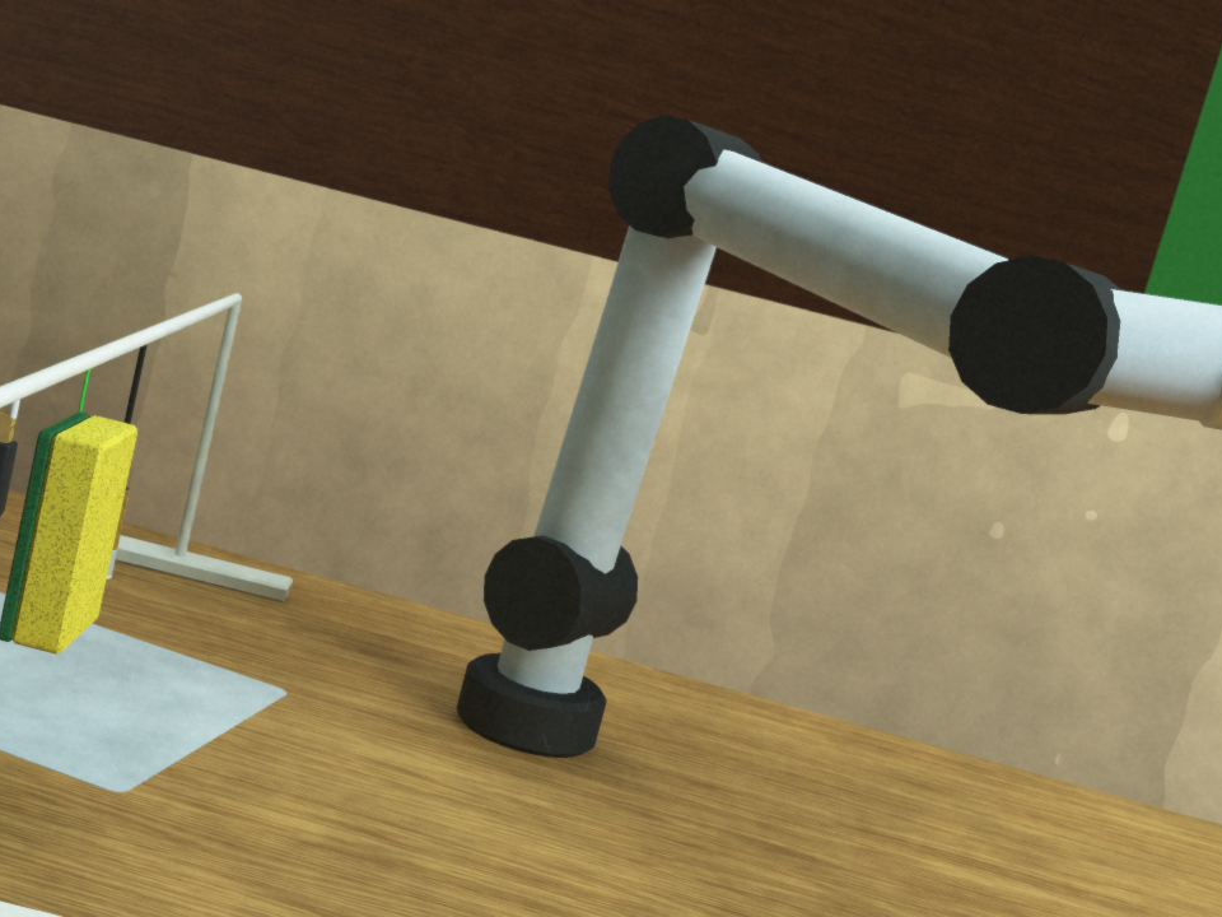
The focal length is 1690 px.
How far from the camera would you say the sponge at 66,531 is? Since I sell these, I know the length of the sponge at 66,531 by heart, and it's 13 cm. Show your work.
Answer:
Actual span = 13.0 cm (from the question)
Edge pixels: (41, 649), (91, 418)
Apparent span = sqrt((91 - 41)**2 + (649 - 418)**2) = 236 px
Depth = focal length * actual span / apparent span = 1690 * 13.0 / 236 = 93.1 cm
